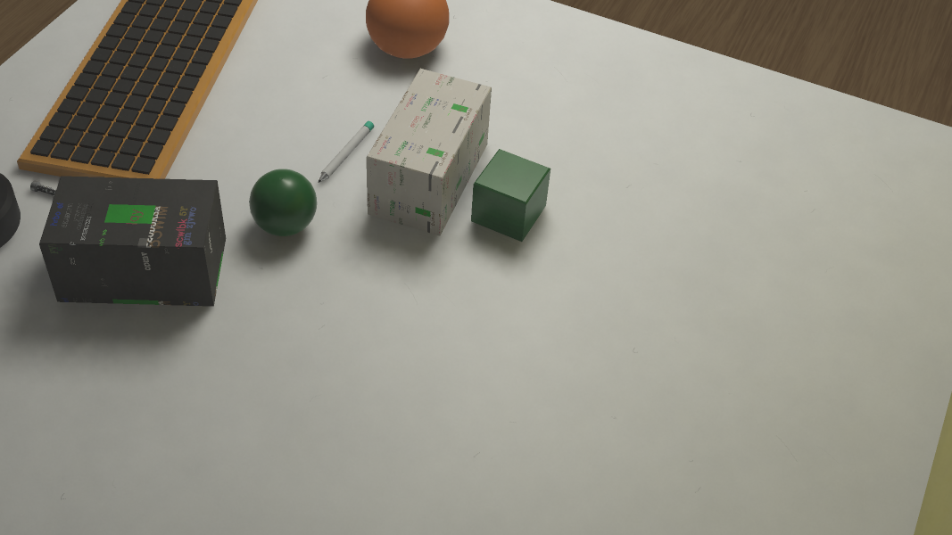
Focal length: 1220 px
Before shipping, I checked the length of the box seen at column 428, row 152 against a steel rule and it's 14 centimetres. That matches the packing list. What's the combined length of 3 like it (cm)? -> 42 centimetres
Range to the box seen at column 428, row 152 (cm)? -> 100.8 centimetres
